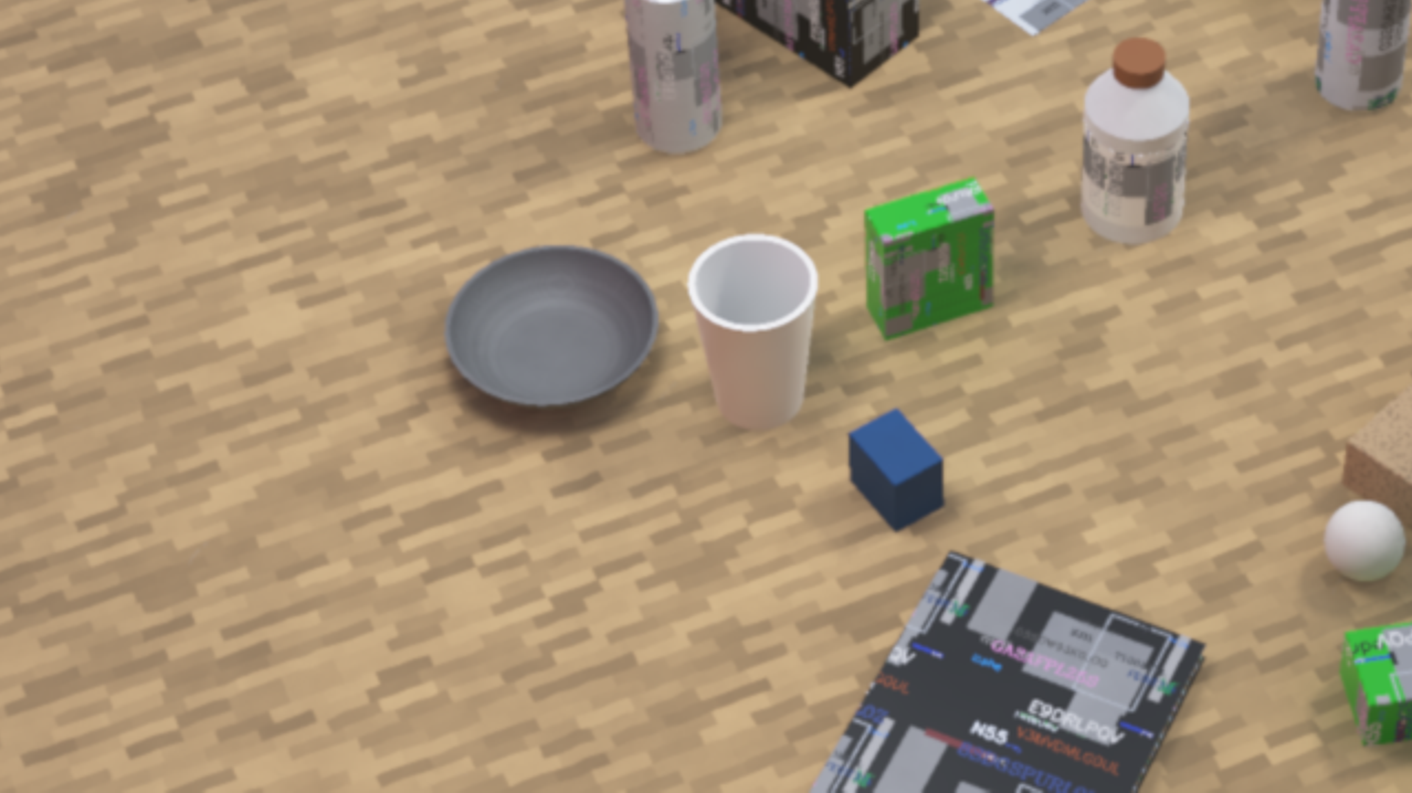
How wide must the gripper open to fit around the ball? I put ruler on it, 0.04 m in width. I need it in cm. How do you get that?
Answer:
Real size = 4.0 cm (from the question)
There's nothing to calculate: the width is 4.0 cm.
